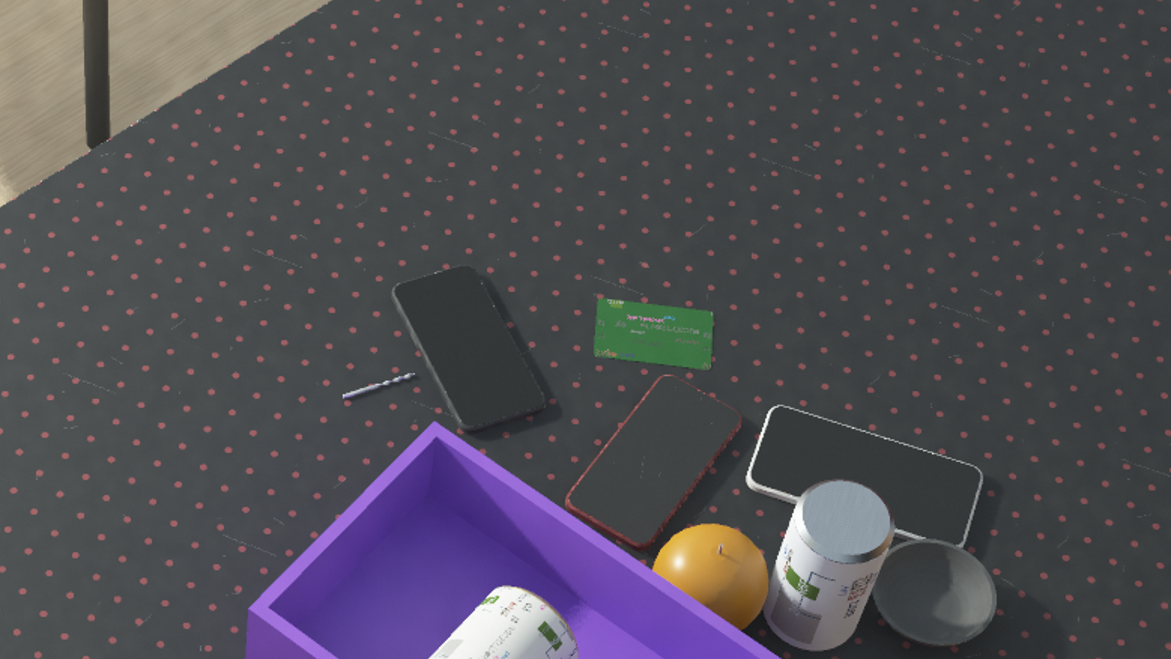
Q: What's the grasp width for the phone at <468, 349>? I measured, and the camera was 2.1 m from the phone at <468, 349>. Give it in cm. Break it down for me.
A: Depth = 210.0 cm, as given
Endpoints: (429, 368), (507, 328)
Span in pixels = √((507 − 429)² + (368 − 328)²) = 88 px
Focal length ≈ 2830 px
True span = depth × span in pixels / focal length = 210.0 × 88 / 2830 = 6.5 cm
